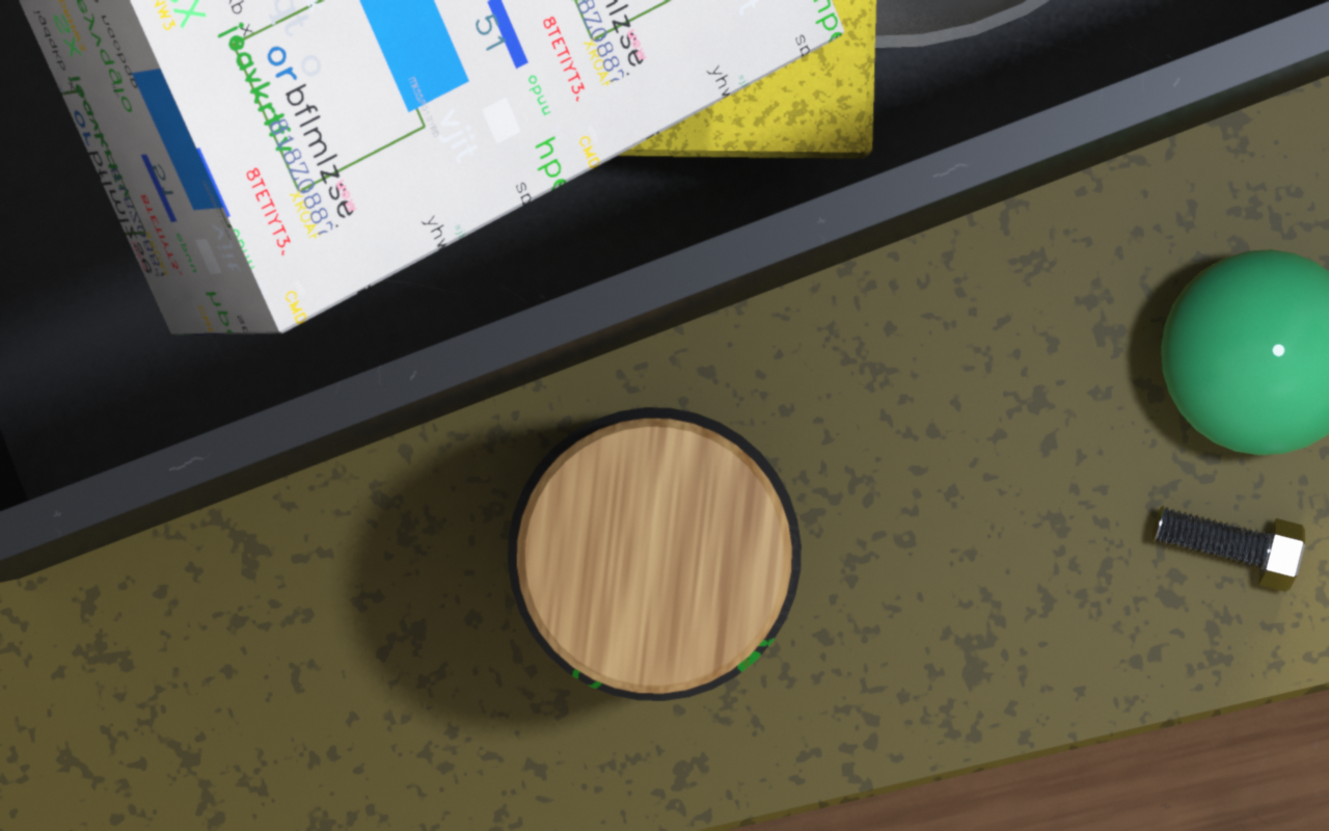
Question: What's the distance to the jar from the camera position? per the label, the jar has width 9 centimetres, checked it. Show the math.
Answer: True size ~ 9.0 cm (your figure)
Endpoints: (508, 554), (801, 554)
Size in the image = 801 - 508 = 293 px
Focal length ~ 4640 px
Depth = focal length * true size / size in the image = 4640 * 9.0 / 293 = 142.5 cm
